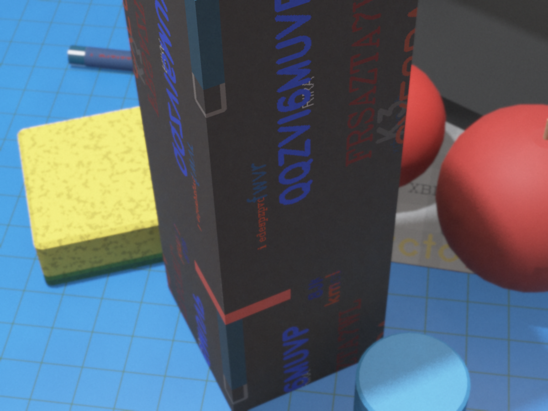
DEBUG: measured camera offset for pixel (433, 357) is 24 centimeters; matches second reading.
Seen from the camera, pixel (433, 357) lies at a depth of 24 centimeters.
